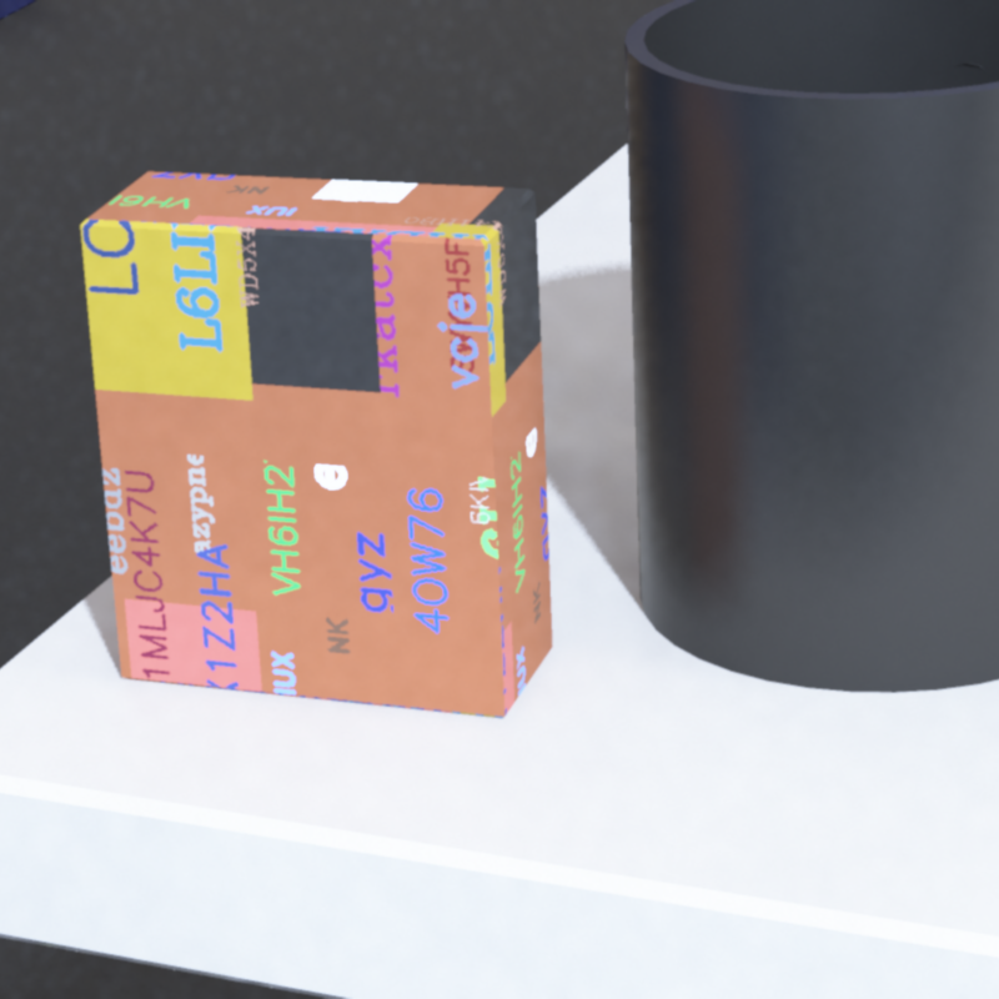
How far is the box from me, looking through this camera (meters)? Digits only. 0.539
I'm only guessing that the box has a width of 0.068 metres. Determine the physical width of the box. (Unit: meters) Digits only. 0.071
